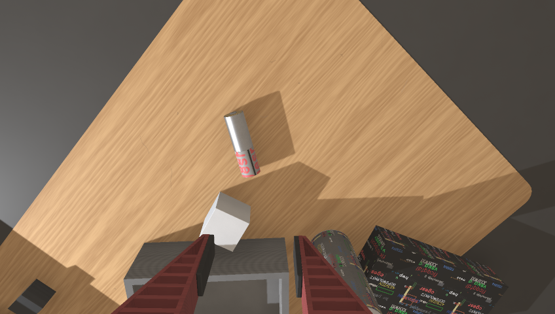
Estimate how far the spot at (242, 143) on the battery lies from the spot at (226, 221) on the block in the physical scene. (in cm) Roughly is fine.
9
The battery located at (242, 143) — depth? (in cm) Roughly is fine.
35
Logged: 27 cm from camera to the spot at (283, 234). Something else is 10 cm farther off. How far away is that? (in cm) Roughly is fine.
37
